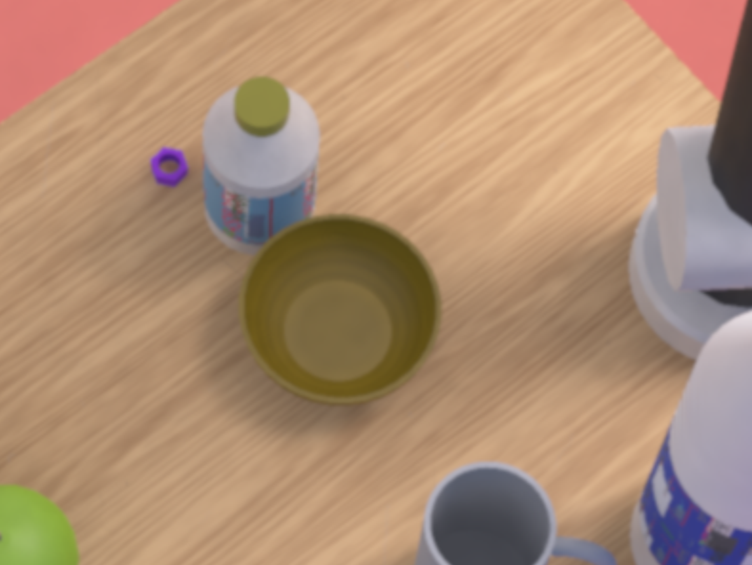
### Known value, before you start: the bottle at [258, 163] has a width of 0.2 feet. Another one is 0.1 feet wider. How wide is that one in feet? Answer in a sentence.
Going by the figure you gave, it's 0.3 feet.

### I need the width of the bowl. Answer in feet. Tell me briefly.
0.4 feet wide.

